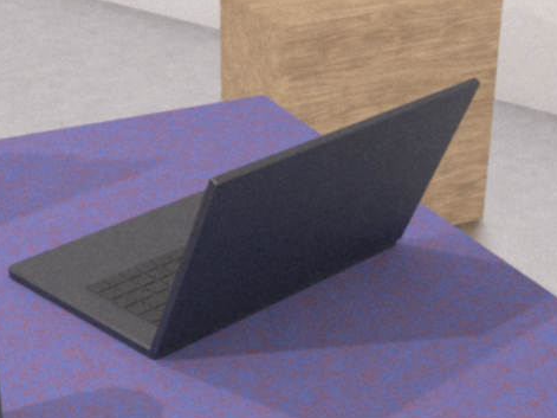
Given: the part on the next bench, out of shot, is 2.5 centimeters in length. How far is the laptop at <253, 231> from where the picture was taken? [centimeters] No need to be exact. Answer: around 103 centimeters
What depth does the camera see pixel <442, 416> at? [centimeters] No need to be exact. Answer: around 100 centimeters
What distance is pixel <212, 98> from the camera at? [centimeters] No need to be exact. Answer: around 362 centimeters
